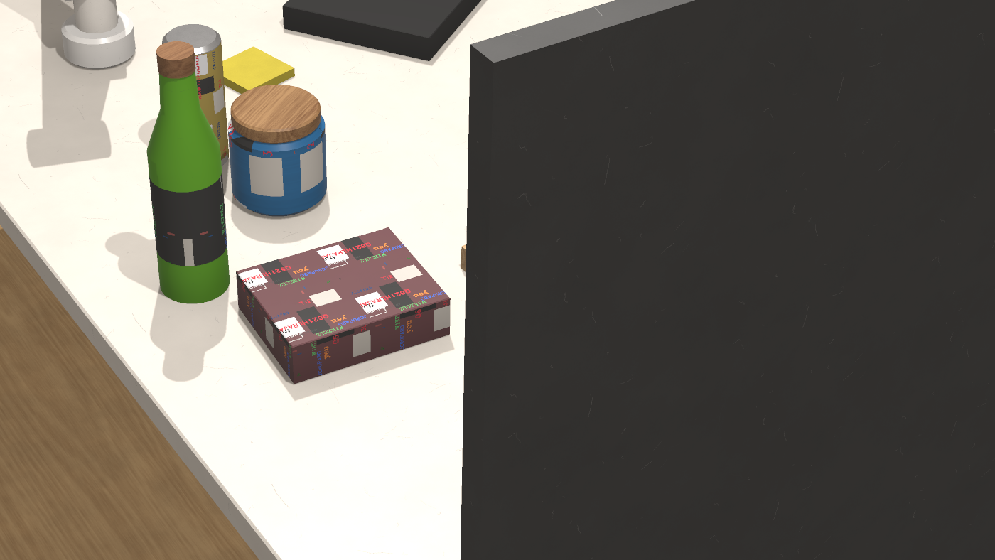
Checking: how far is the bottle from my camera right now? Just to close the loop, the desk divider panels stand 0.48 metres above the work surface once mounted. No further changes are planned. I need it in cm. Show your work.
Real size ~ 5.8 cm
Edge pixels: (149, 175), (221, 169)
Size in the image = sqrt((221 - 149)**2 + (175 - 169)**2) = 72 px
Focal length ~ 1940 px
Distance from the camera = focal length * real size / size in the image = 1940 * 5.8 / 72 = 156.3 cm
